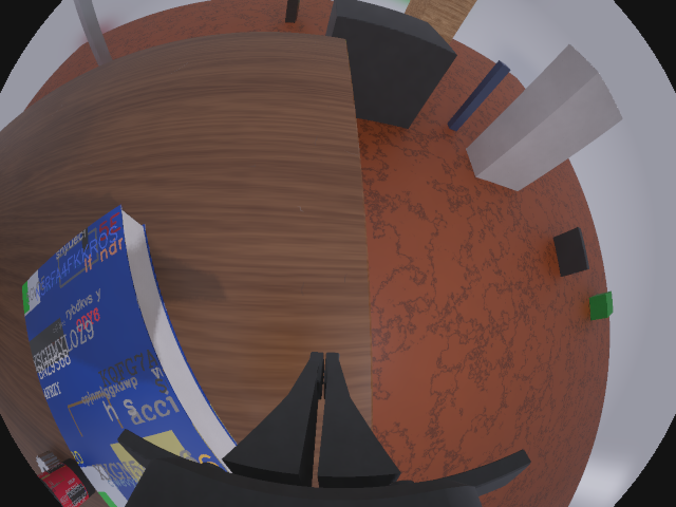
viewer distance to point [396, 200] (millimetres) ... 1095
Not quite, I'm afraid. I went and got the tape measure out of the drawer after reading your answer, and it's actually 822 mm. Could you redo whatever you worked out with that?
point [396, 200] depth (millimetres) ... 822
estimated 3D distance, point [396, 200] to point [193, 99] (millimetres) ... 771
